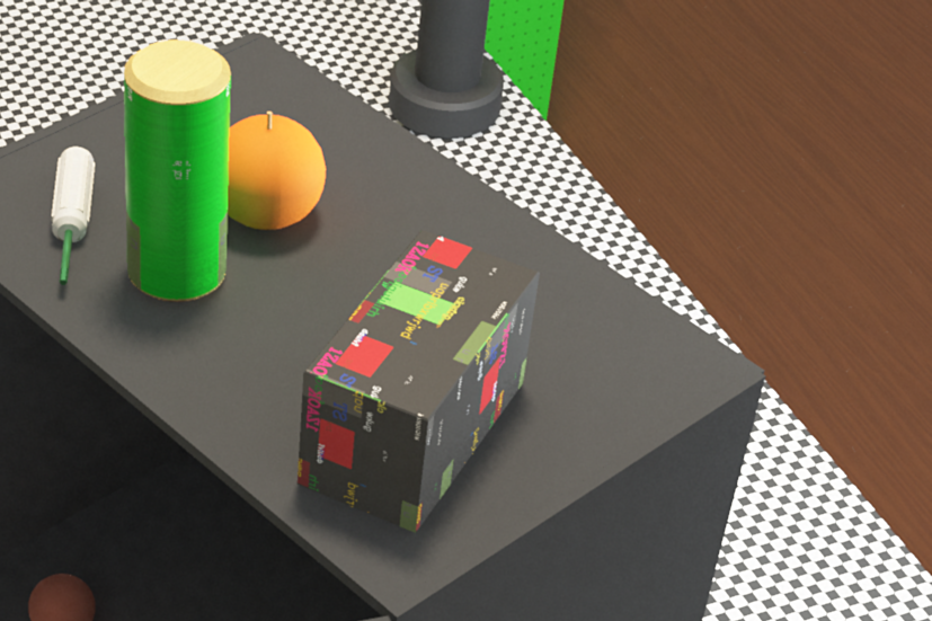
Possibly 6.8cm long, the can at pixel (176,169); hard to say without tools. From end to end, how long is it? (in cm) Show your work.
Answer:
Depth ≈ 113.5 cm
Opposite edges: (177, 40), (177, 301)
Span in the image = 301 - 40 = 261 px
Focal length ≈ 2200 px
Physical span = depth · span in the image / focal length = 113.5 · 261 / 2200 = 13.5 cm
